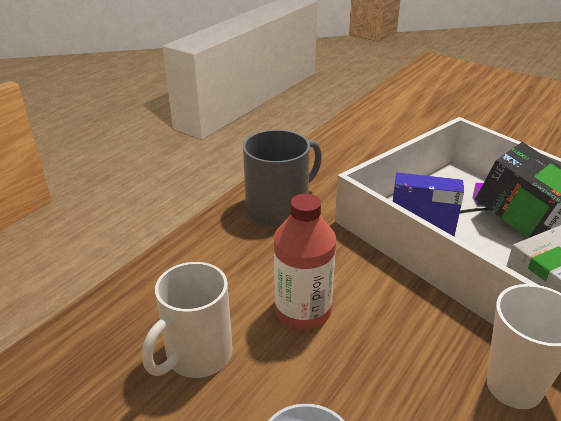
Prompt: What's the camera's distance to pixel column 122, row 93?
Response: 280.5 cm

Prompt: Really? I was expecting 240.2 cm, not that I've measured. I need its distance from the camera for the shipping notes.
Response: 280.5 cm

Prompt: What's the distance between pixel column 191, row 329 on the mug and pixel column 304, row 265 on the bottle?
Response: 12.6 cm

